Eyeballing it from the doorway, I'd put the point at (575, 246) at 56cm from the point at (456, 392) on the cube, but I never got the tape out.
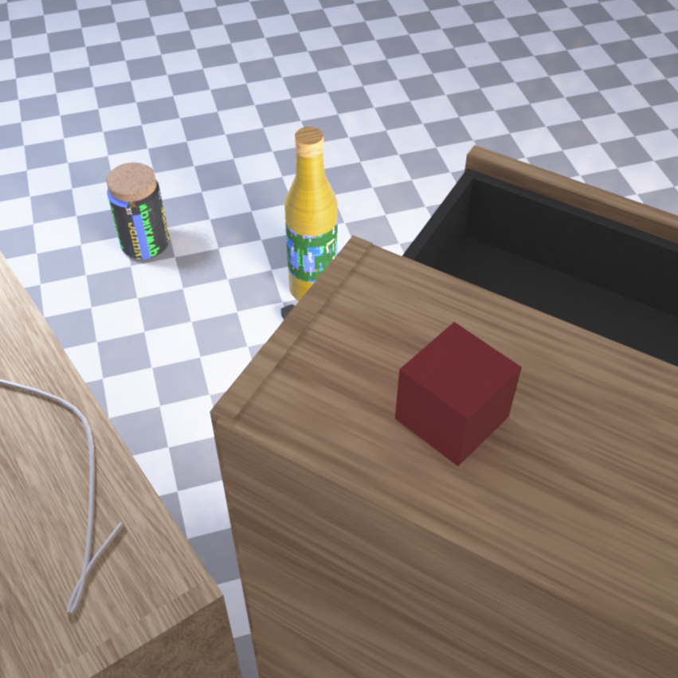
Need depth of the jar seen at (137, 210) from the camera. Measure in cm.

109cm.

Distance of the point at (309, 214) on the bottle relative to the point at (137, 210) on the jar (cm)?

23cm.

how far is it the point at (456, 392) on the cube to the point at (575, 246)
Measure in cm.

24cm.

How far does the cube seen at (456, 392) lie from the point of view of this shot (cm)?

43cm.

